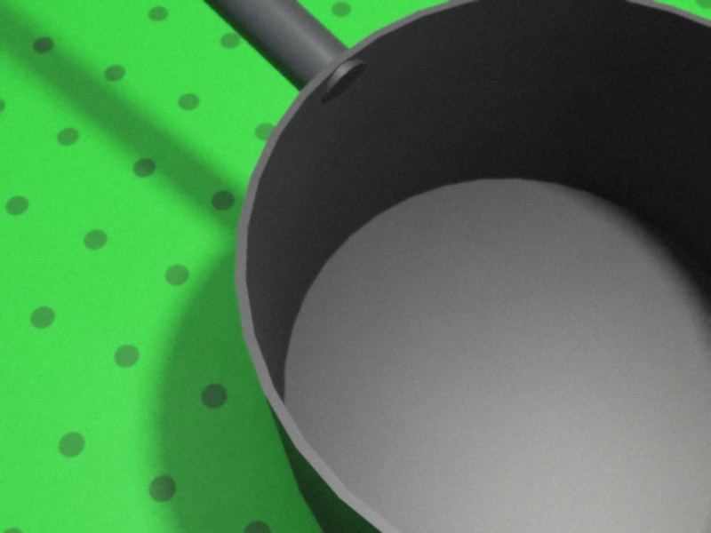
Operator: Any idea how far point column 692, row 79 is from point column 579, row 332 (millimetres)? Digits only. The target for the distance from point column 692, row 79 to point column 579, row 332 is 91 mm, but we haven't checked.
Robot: 109
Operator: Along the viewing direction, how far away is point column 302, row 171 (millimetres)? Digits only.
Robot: 317
